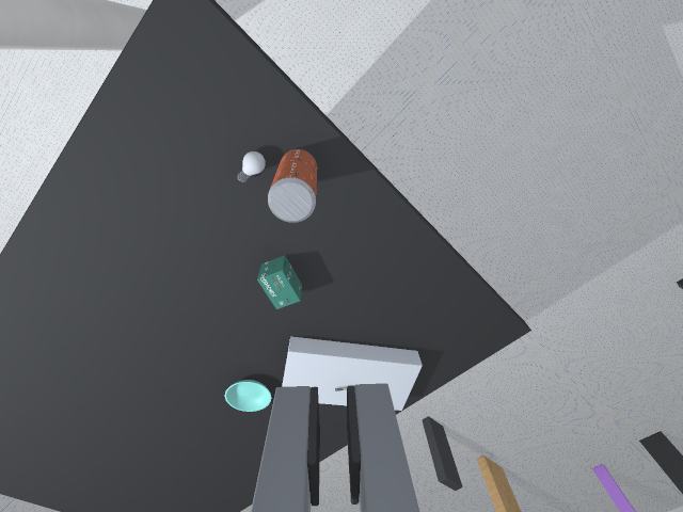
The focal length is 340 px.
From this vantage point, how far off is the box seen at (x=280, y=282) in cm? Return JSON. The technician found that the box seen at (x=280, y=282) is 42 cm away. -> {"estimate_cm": 42}
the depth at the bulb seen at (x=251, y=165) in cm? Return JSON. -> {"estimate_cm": 36}
